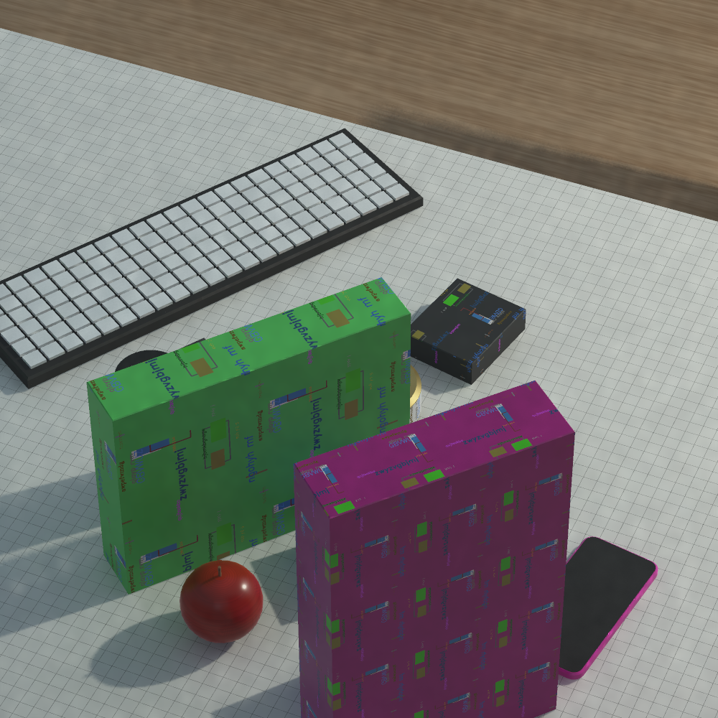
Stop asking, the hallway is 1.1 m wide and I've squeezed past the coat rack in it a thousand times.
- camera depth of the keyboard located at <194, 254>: 2.57 m.
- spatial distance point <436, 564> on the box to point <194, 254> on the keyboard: 0.65 m.
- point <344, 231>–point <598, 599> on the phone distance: 0.5 m.
